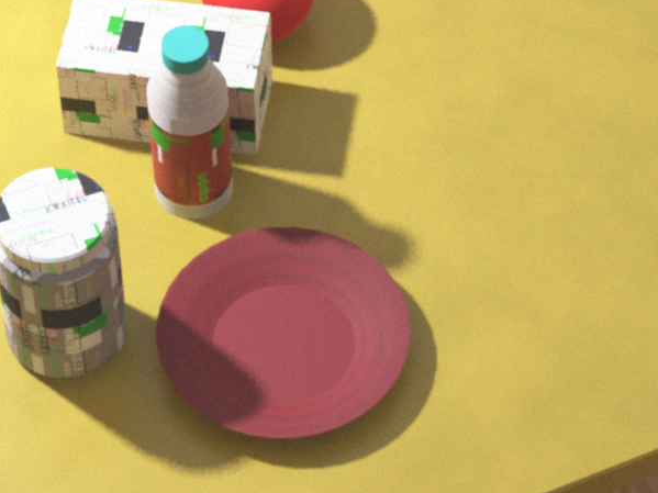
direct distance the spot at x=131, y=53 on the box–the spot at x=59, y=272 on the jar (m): 0.2
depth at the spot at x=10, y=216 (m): 2
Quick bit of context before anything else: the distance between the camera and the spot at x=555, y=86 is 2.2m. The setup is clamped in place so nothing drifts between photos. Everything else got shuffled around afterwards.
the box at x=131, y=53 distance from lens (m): 2.1
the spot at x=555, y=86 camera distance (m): 2.2
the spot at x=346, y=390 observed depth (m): 2
